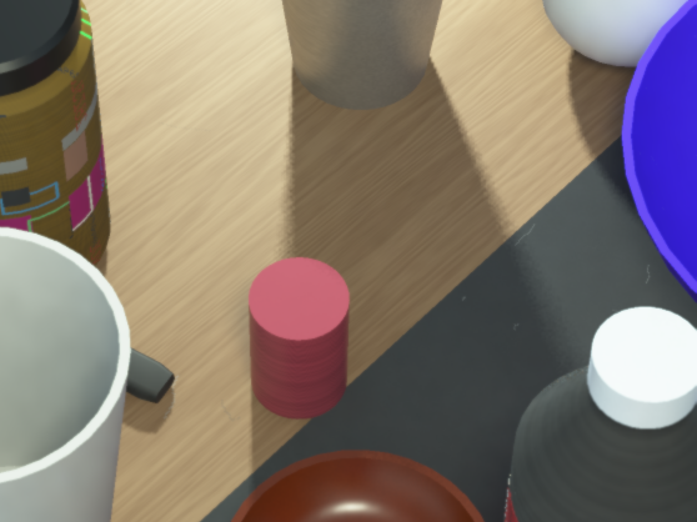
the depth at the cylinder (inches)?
33 inches
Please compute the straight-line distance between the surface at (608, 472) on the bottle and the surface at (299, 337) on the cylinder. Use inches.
6.5 inches
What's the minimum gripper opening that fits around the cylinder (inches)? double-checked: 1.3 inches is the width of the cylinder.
1.3 inches
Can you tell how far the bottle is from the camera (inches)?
28.6 inches
